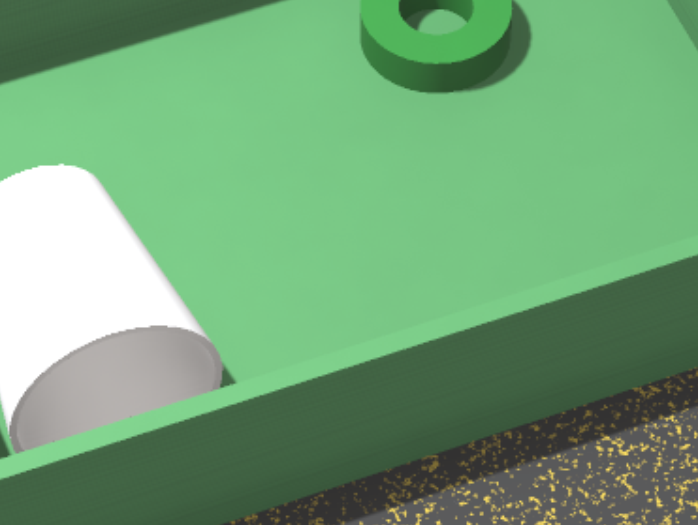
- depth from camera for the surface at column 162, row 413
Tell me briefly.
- Roughly 145cm.
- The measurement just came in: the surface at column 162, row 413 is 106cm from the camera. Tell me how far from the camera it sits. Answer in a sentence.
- It's 106cm away.
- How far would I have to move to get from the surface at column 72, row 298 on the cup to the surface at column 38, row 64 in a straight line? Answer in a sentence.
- It comes to 15cm.
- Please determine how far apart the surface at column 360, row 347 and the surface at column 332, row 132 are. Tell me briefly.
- Straight line: 13cm.
